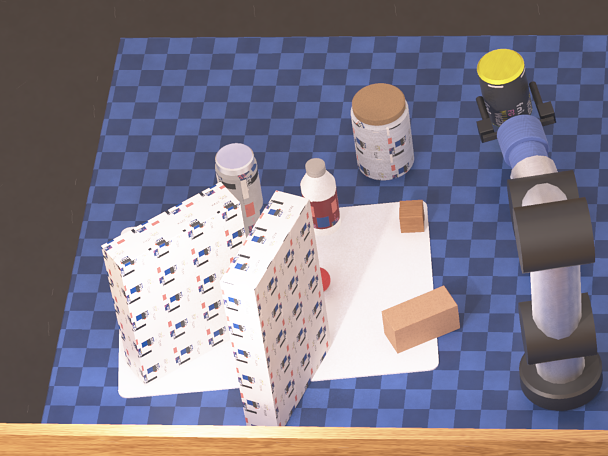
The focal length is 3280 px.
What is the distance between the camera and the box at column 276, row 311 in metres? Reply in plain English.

In camera coordinates, the box at column 276, row 311 has a depth of 4.67 m.

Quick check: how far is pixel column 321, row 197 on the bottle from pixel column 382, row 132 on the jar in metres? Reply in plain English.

The direct distance between pixel column 321, row 197 on the bottle and pixel column 382, row 132 on the jar works out to 0.15 m.

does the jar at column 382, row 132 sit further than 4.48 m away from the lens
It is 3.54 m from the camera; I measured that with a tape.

No

